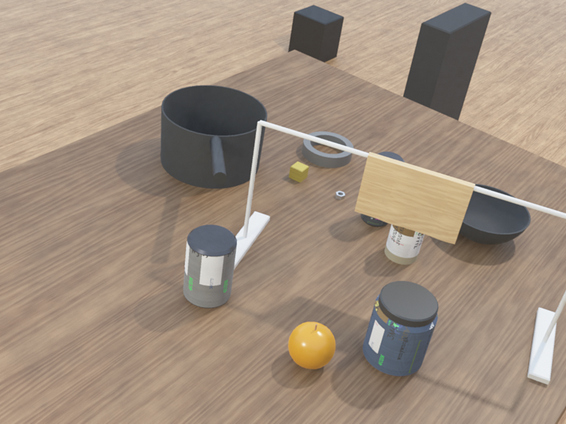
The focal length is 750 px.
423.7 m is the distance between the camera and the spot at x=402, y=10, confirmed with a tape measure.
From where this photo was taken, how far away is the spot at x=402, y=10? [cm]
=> Roughly 423.7 cm. The 423.7 m figure must have the wrong number or unit.
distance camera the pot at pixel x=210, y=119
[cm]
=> 152.6 cm
